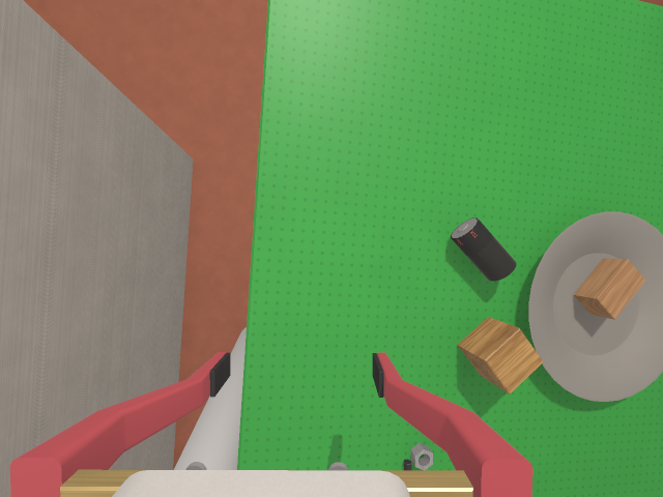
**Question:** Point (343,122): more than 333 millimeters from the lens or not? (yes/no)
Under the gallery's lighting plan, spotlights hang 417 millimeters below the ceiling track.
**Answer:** no

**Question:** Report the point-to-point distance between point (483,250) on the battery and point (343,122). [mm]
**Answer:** 152

